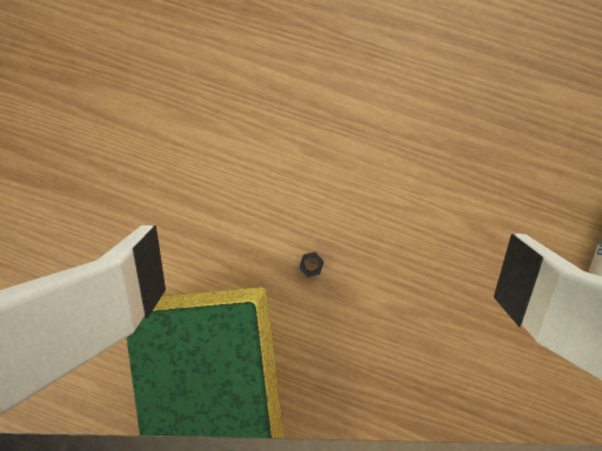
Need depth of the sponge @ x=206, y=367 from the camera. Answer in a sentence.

The range from the camera to the sponge @ x=206, y=367 is 17.8 cm.

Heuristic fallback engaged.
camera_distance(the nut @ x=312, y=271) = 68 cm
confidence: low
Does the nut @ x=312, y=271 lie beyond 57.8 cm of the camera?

No

